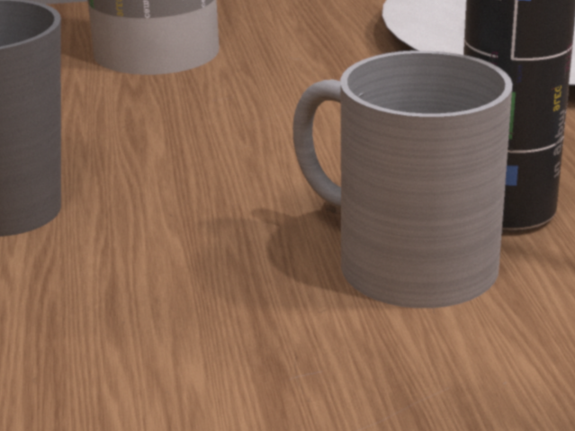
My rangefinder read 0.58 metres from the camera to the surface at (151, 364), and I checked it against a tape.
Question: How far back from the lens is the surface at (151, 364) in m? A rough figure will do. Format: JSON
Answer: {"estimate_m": 0.58}

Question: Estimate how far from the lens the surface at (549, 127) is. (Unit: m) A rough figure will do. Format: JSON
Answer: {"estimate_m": 0.65}

